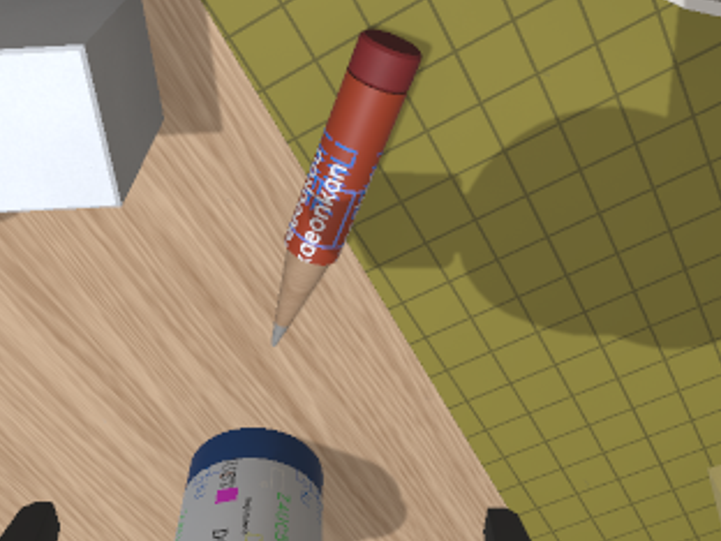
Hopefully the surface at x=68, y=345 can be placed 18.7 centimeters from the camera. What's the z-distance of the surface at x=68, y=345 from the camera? The surface at x=68, y=345 is at a depth of 25.8 centimeters.
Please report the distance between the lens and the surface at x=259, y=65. The surface at x=259, y=65 has a depth from the camera of 20.6 centimeters.
